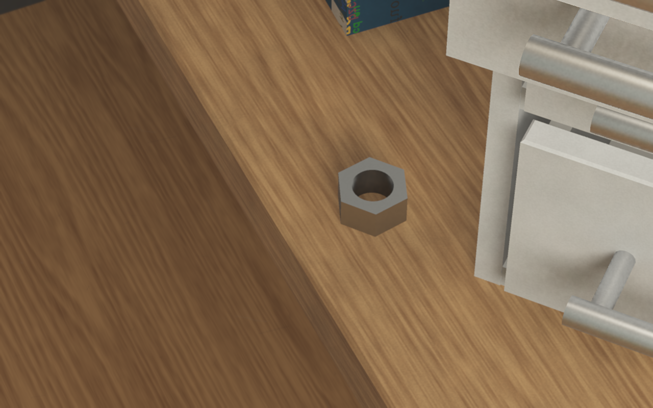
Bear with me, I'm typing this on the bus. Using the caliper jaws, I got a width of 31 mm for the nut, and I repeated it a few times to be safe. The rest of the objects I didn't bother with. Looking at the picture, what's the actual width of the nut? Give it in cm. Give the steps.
Real size = 3.1 cm, as given
Answer: 3.1 cm
